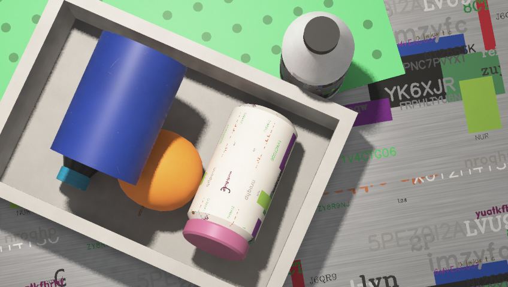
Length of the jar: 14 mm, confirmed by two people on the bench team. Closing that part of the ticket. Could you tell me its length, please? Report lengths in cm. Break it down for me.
14 mm can't be right, so I'll go by the picture.
Distance from the camera ~ 106.2 cm
Edges: (210, 253), (271, 109)
Size in pixels = sqrt((271 - 210)**2 + (253 - 109)**2) = 156 px
Focal length ~ 1160 px
True size = distance from the camera * size in pixels / focal length = 106.2 * 156 / 1160 = 14.3 cm
